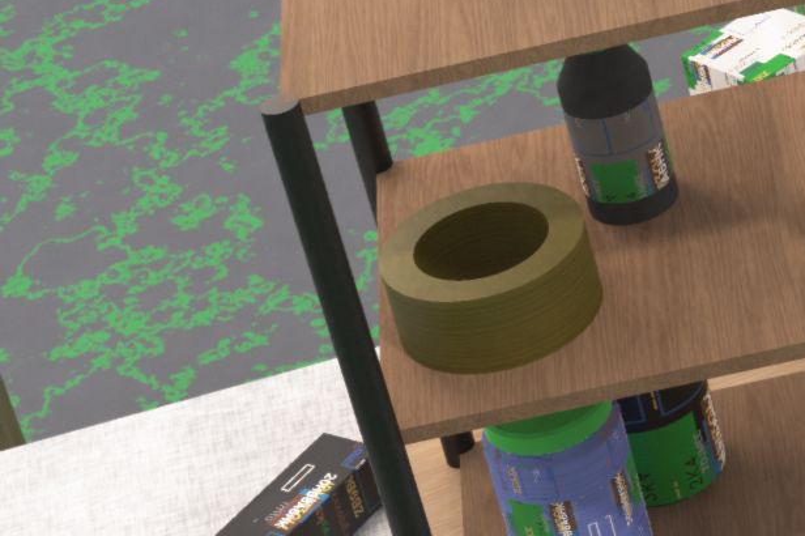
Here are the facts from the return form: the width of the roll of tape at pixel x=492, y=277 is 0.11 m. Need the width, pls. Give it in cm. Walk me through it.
Actual size ≈ 11.0 cm, as given
There's nothing to calculate: the width is 11.0 cm.
